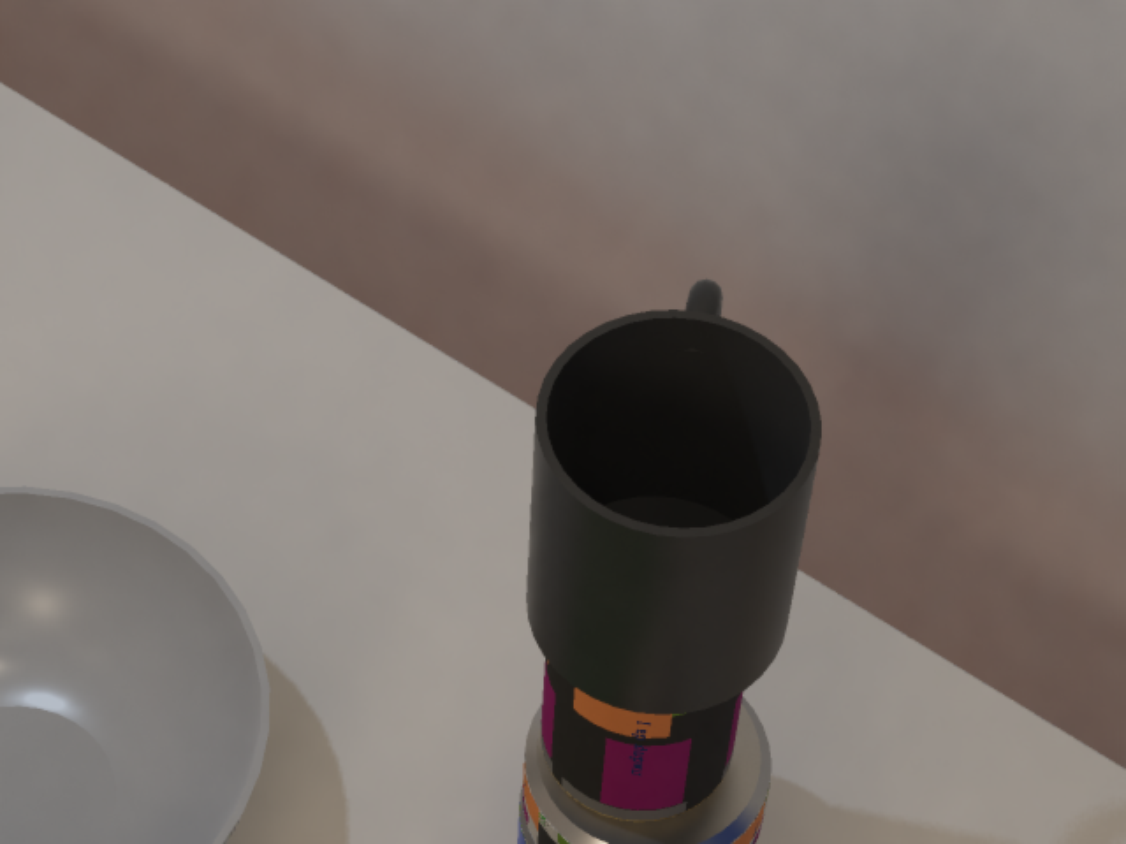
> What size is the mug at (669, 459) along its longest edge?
119 millimetres
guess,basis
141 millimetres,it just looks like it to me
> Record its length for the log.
119 millimetres
